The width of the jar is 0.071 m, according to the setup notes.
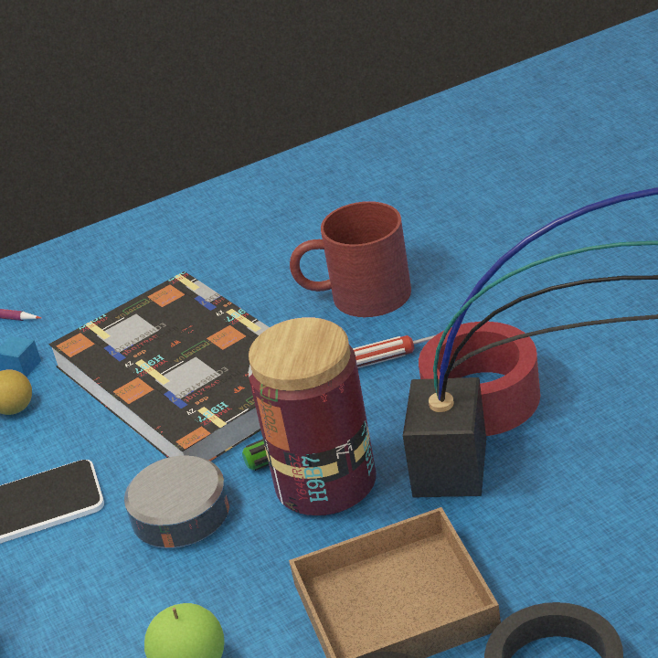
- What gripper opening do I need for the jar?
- 0.071 m
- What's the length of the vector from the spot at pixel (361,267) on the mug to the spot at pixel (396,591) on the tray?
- ~0.317 m
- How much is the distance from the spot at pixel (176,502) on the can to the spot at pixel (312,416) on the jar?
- ~0.123 m
